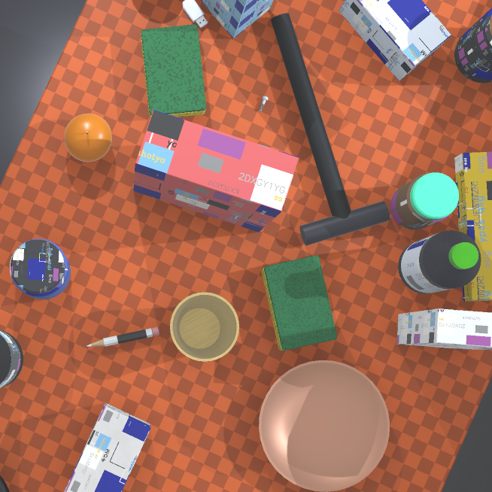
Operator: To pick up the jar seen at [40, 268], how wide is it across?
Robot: 0.07 m or so.
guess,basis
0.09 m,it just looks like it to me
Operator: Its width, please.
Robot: About 0.07 m across.
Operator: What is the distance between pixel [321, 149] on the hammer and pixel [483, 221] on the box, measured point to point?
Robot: I'd say 0.22 m.
